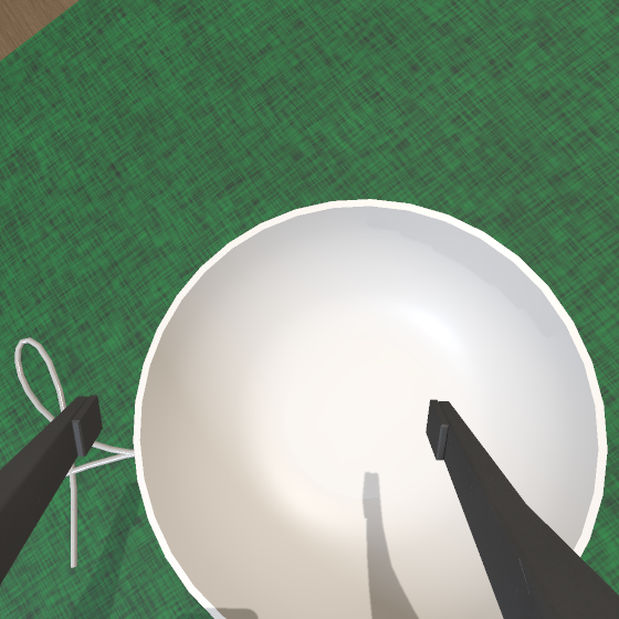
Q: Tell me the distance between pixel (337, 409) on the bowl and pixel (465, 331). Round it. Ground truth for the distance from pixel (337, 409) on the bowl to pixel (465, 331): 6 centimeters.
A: 6 centimeters
